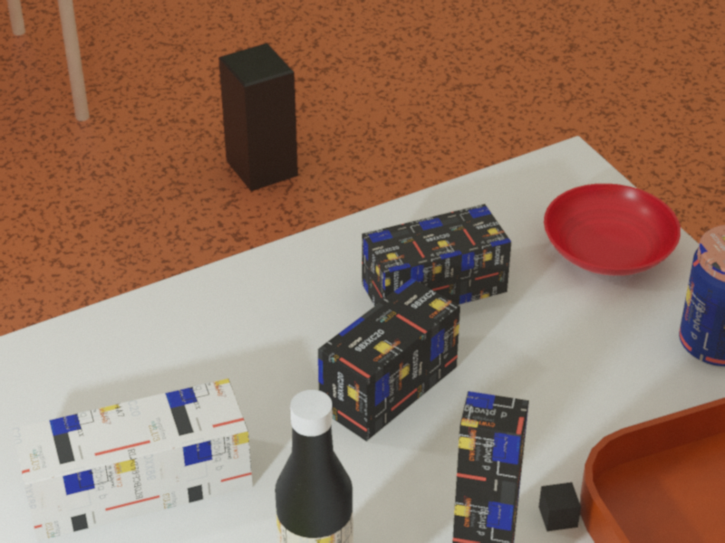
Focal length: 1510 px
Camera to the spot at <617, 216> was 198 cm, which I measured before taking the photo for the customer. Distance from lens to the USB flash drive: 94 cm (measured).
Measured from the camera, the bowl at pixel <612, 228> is 197.1 cm away.
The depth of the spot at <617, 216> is 198 cm.
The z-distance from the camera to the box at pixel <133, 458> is 155.5 cm.
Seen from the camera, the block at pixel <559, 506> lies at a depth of 158.1 cm.
